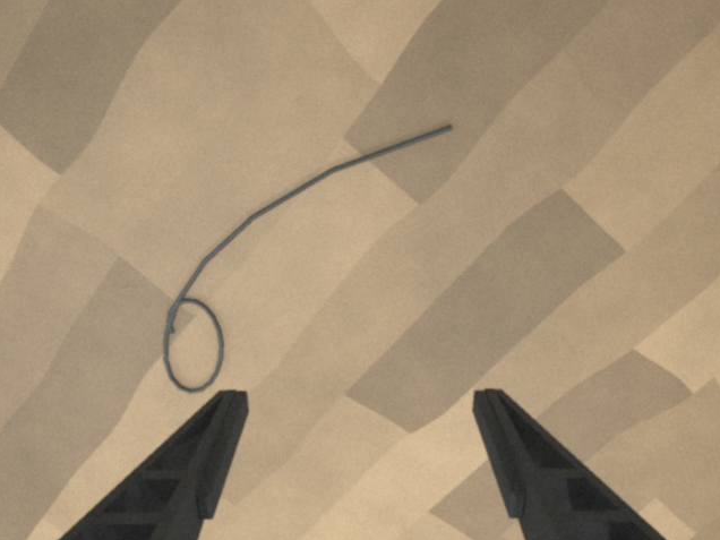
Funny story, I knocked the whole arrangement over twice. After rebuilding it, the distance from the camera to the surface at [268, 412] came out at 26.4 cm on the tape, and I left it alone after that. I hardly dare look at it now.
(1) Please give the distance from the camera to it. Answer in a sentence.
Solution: The surface at [268, 412] has a depth from the camera of 26.4 cm.
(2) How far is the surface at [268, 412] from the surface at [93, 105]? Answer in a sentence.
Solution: The distance from the surface at [268, 412] to the surface at [93, 105] is 16.7 cm.
